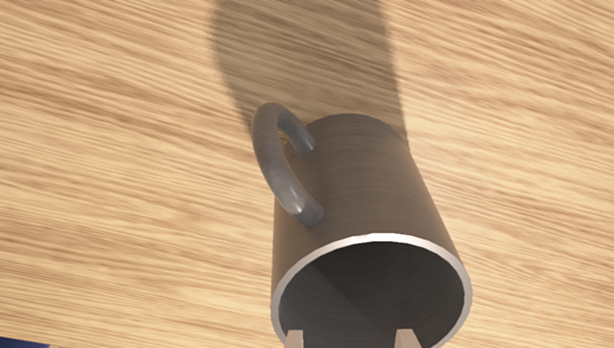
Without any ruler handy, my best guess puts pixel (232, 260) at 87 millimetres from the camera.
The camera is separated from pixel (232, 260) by 277 millimetres.
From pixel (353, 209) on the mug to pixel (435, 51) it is 98 millimetres.
